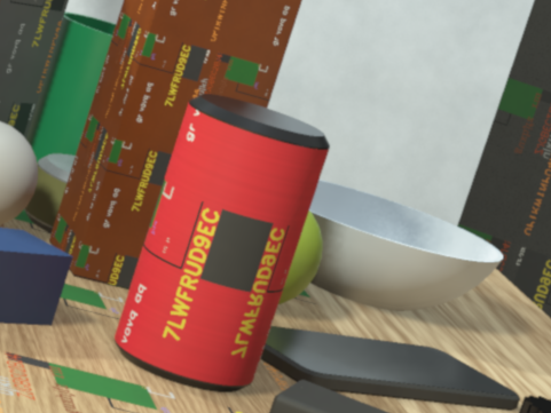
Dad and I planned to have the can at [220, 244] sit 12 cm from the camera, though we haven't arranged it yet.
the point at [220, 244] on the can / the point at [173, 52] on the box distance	17 cm.
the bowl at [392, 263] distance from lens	125 cm.
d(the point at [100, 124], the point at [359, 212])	29 cm.
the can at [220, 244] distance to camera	97 cm.
